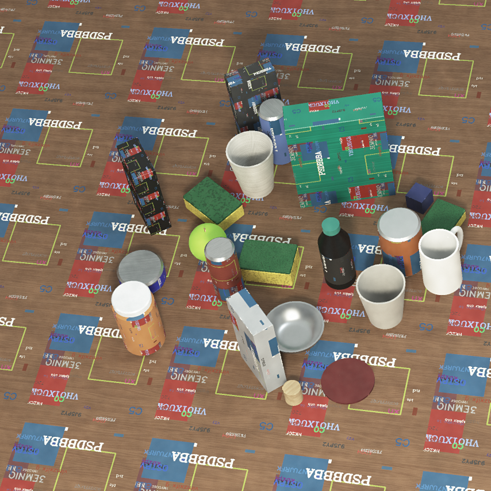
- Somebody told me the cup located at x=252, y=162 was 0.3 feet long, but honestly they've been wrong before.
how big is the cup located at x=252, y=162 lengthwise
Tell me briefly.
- I'd say 0.4 feet.
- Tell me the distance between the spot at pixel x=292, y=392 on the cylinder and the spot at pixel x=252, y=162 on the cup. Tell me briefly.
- I'd say 1.7 feet.
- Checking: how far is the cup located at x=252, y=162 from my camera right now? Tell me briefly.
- Close to 12 feet.
